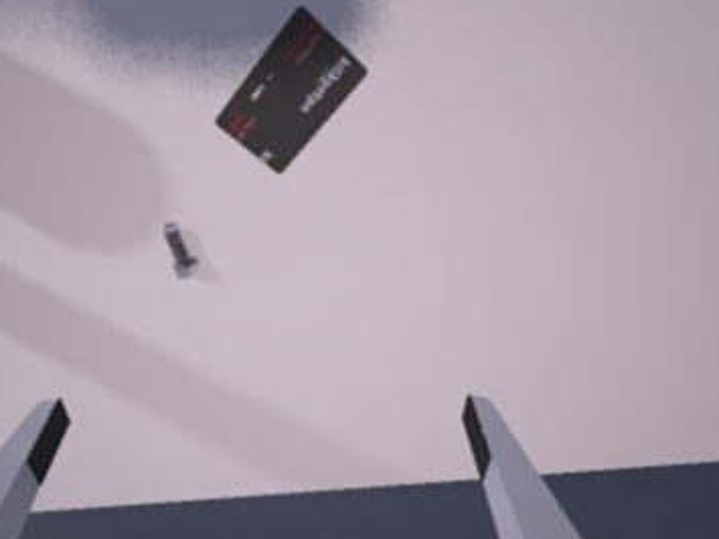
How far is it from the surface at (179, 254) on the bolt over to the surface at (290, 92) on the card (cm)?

13.6 centimetres

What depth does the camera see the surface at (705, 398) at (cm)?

51.7 centimetres

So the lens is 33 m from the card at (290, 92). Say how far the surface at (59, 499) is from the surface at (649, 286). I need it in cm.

61.9 centimetres

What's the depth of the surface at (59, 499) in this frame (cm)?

53.8 centimetres

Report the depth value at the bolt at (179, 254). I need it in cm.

37.2 centimetres

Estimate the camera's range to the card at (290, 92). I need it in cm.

I think there's been a mix-up: it looks like 33.2 centimetres, not 33 m.

